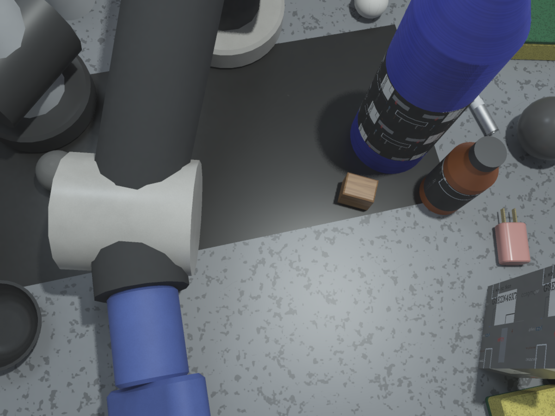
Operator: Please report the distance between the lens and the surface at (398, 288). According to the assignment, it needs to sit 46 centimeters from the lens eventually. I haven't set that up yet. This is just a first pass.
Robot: 58.3 centimeters
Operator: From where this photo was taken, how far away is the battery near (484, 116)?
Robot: 63.1 centimeters
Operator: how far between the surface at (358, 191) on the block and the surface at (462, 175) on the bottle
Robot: 10.6 centimeters
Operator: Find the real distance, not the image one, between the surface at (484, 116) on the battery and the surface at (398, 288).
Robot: 22.2 centimeters
